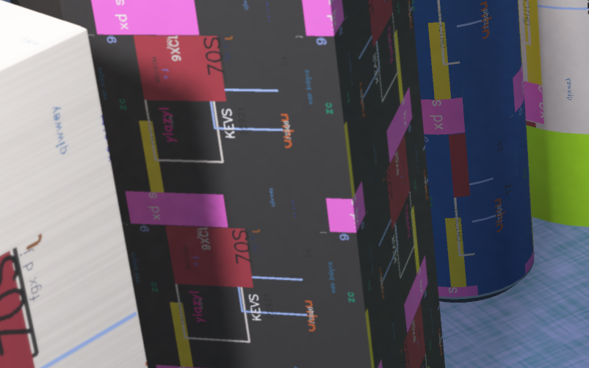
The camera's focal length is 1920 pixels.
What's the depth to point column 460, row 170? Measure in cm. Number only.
66.9
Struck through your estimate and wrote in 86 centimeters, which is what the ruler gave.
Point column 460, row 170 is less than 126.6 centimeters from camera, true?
Yes
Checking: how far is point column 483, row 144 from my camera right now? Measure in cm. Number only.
85.6
